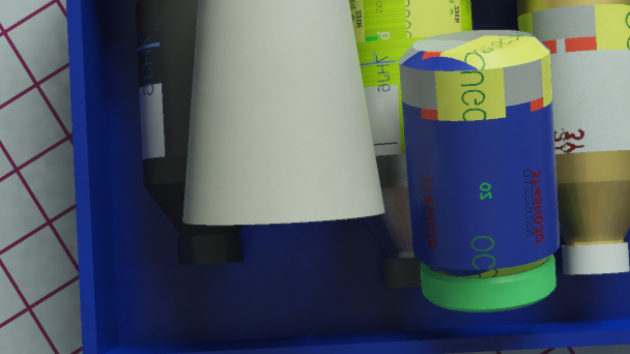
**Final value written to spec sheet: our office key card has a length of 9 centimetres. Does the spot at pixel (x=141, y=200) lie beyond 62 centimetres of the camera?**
Yes

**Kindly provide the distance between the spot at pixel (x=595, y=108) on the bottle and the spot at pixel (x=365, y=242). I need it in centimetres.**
About 13 centimetres, straight-line.

